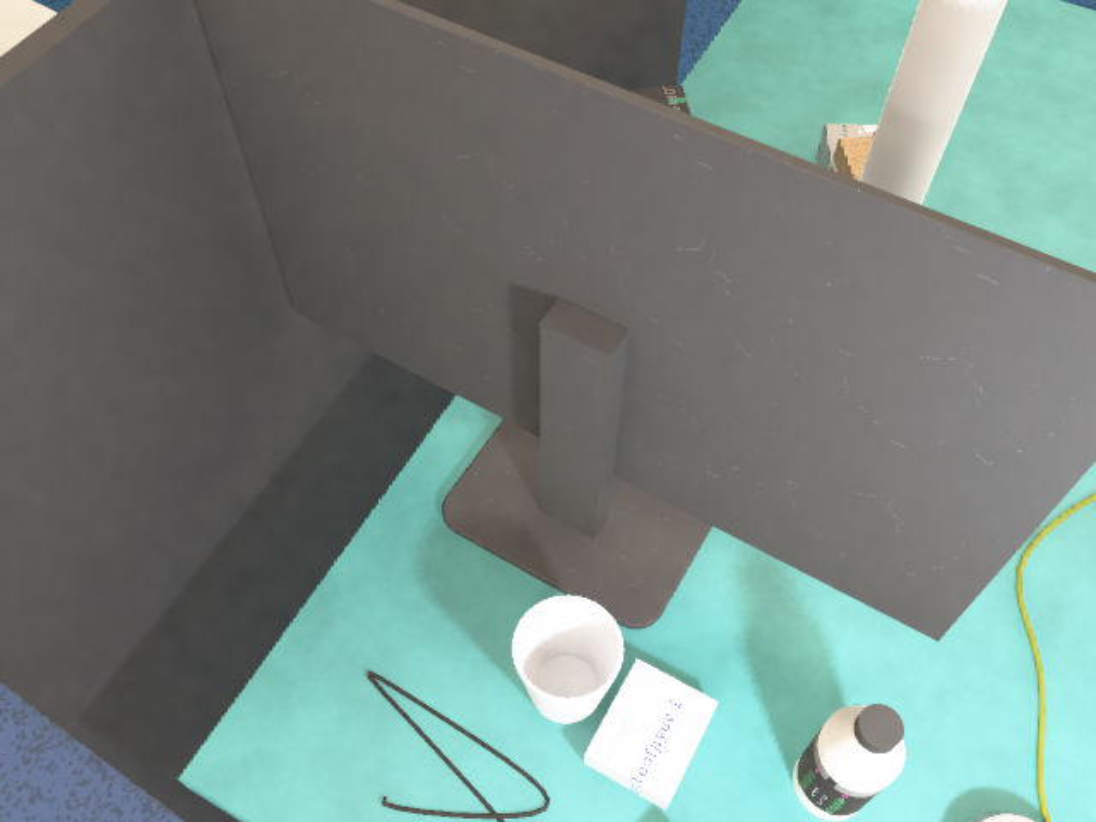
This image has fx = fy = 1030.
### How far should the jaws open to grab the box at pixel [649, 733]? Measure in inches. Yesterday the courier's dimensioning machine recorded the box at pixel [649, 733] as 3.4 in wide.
3.4 in

